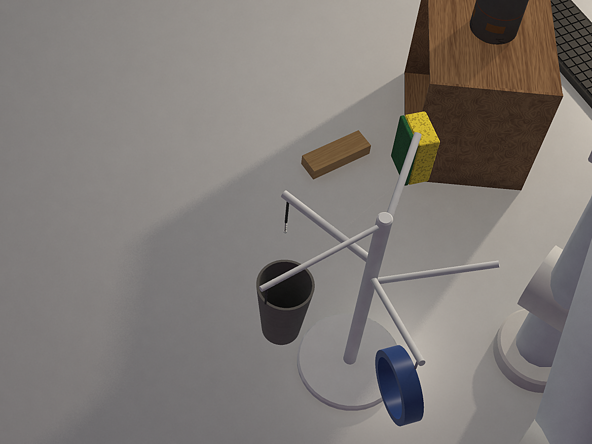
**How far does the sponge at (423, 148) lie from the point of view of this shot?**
1213mm

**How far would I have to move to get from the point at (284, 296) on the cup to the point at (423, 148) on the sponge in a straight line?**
266mm

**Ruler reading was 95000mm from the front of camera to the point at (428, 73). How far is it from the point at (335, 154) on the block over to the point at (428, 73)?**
279mm

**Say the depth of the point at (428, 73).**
I think there's been a mix-up: it looks like 1742mm, not 95000mm.

